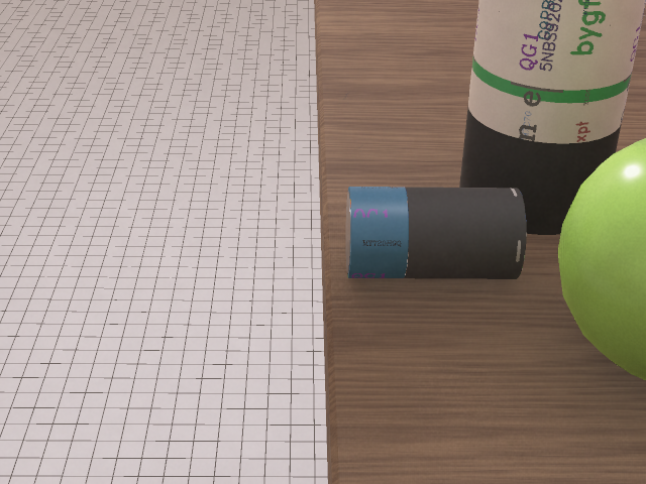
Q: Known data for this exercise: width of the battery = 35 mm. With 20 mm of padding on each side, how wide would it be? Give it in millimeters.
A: 75 mm
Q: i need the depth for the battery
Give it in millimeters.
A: 379 mm
